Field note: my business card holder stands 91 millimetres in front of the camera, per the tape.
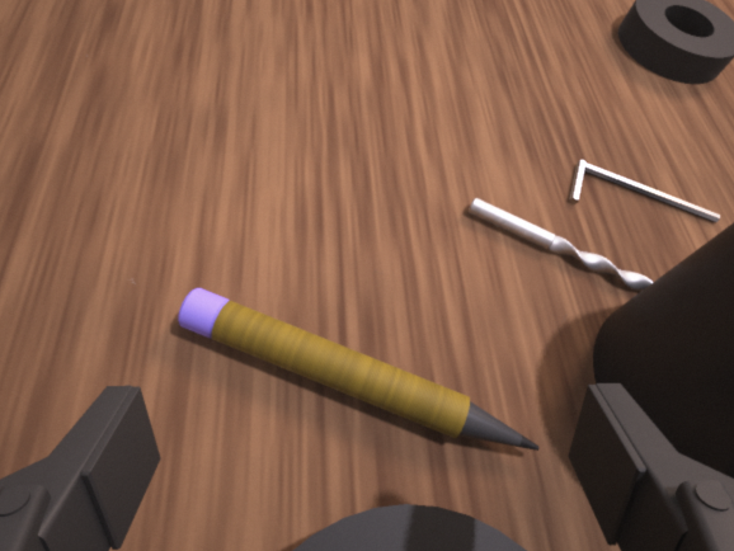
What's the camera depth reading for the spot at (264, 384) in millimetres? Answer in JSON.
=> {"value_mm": 171}
